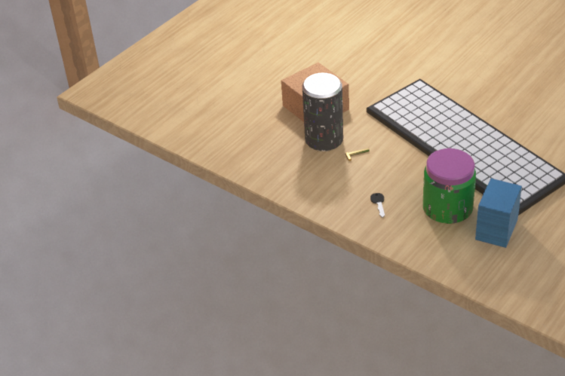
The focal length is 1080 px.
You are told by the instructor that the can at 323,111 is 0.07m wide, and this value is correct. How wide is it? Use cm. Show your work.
Real span ≈ 7.0 cm (from the question)
So the width is 7.0 cm.
